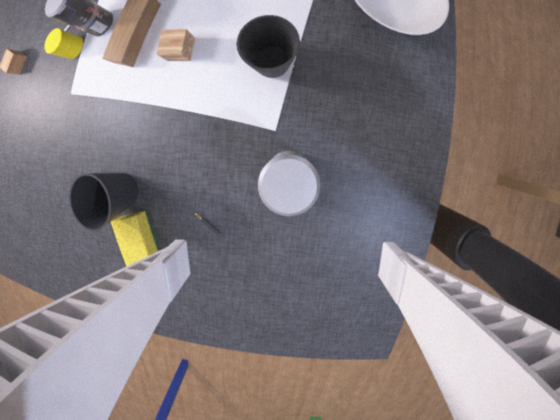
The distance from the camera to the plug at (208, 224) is 417 millimeters.
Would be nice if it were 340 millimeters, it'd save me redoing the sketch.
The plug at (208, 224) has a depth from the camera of 417 millimeters.
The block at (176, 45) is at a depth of 316 millimeters.
